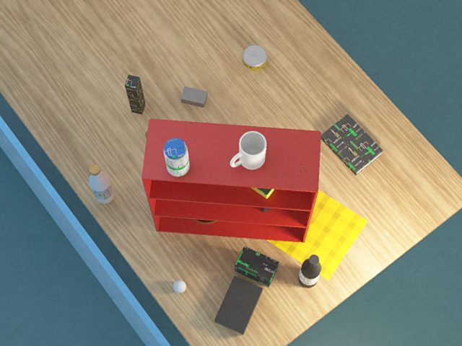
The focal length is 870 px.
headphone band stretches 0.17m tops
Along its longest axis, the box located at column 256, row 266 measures 0.12m.
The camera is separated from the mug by 2.37m.
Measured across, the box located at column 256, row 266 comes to 0.09m.
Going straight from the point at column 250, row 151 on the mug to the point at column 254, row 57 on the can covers 0.7m.
